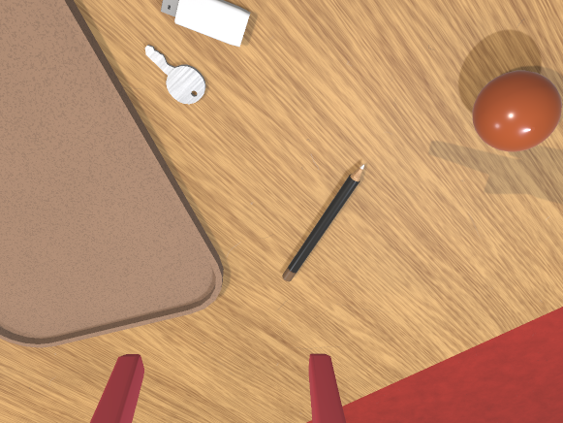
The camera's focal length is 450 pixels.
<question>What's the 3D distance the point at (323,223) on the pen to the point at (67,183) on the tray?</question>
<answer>19.3 cm</answer>
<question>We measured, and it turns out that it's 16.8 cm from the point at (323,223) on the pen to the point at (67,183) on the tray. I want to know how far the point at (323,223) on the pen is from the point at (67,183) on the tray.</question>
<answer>16.8 cm</answer>
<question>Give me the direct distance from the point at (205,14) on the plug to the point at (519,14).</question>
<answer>15.8 cm</answer>
